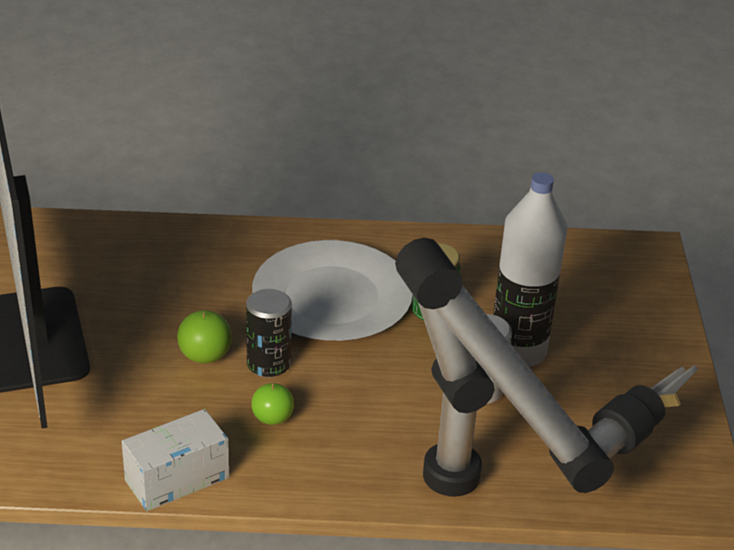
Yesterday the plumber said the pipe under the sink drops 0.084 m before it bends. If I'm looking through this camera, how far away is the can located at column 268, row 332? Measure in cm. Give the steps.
True size ≈ 13.3 cm
Edges: (269, 288), (269, 377)
Size in the image = 377 - 288 = 89 px
Focal length ≈ 1490 px
Depth = focal length · true size / size in the image = 1490 · 13.3 / 89 = 222.7 cm
